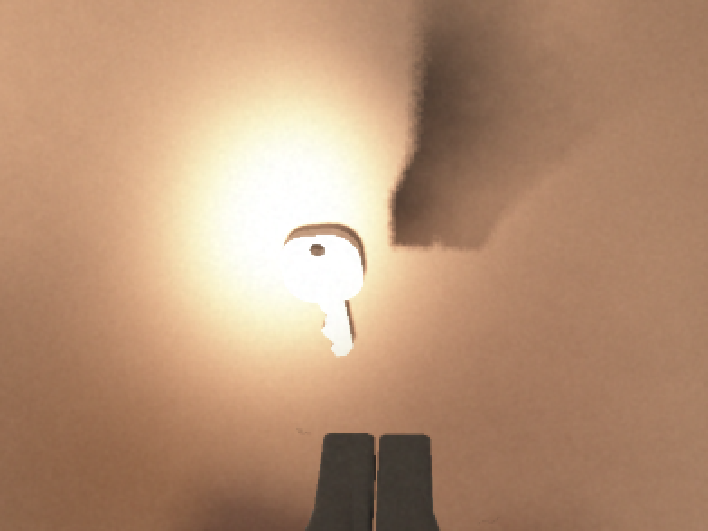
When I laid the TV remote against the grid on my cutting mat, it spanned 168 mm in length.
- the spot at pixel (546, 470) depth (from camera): 203 mm.
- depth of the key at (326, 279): 161 mm.
